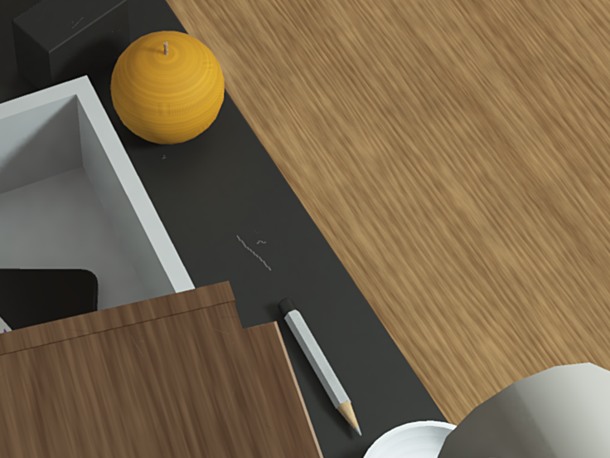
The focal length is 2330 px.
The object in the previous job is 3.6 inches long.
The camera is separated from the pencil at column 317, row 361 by 54.1 inches.
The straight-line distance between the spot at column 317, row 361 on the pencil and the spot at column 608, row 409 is 12.4 inches.
